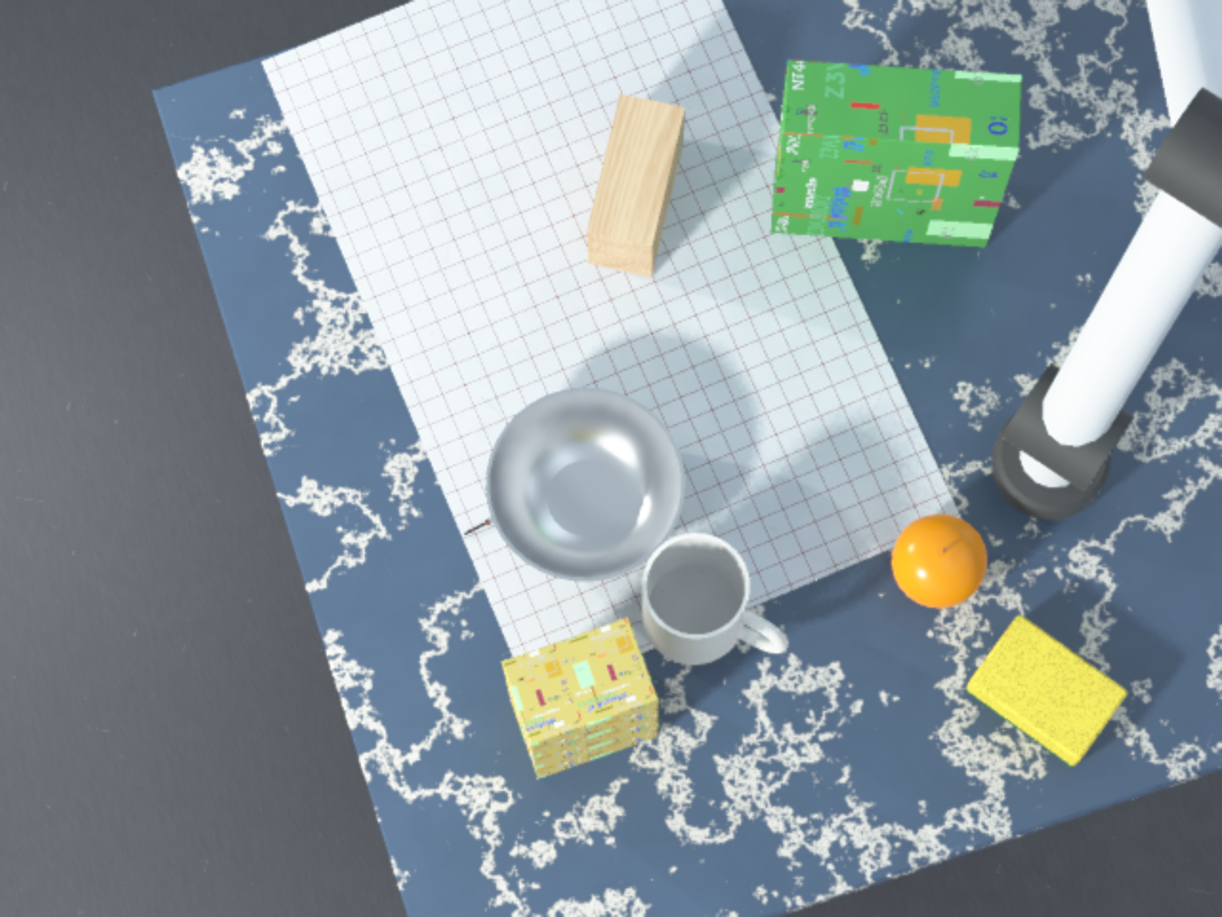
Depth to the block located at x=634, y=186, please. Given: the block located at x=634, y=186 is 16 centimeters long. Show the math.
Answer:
Actual size = 16.0 cm (your figure)
Edge pixels: (616, 268), (655, 102)
Apparent size = √((655 - 616)² + (268 - 102)²) = 171 px
Focal length ≈ 3170 px
Distance from the camera = focal length × actual size / apparent size = 3170 × 16.0 / 171 = 296.6 cm
